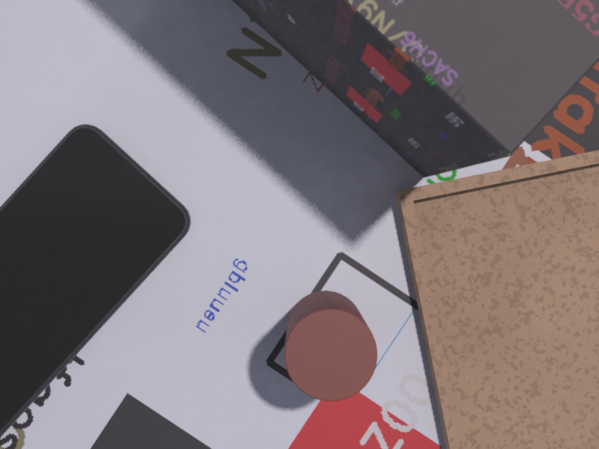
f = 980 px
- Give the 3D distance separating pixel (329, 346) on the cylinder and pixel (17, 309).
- 17.2 centimetres
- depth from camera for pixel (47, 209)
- 48.7 centimetres
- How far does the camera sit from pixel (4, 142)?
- 49.5 centimetres
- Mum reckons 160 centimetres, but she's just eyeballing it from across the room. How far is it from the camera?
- 49.5 centimetres
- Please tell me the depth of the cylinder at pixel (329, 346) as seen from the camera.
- 40.7 centimetres
